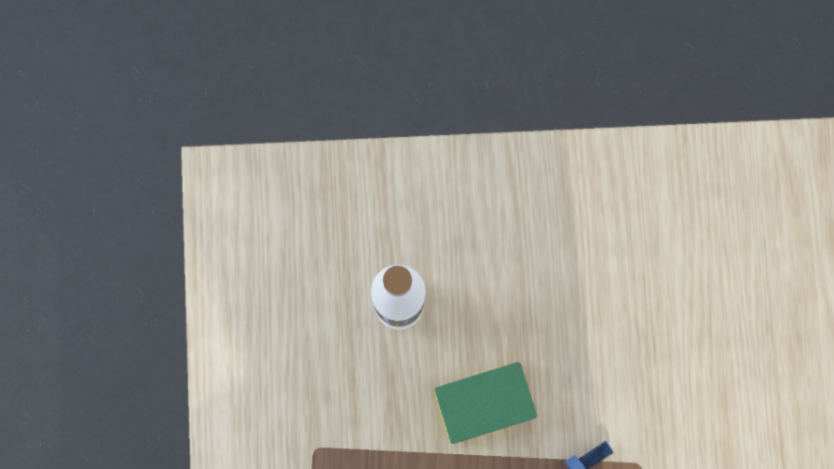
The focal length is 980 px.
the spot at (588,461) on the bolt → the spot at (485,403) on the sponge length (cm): 14
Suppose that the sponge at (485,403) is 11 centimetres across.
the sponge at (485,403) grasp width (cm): 11
